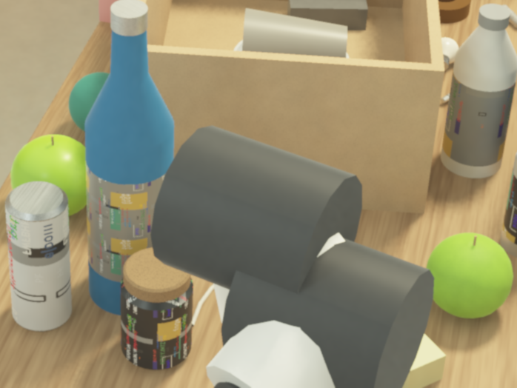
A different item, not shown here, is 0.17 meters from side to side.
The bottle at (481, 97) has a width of 0.06 meters.
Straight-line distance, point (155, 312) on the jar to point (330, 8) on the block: 0.6 meters.
